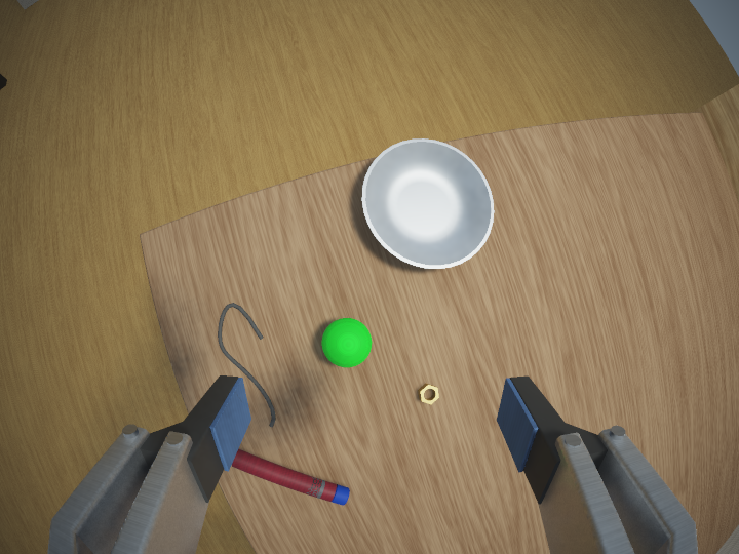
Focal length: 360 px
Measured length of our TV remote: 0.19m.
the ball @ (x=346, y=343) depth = 0.26m
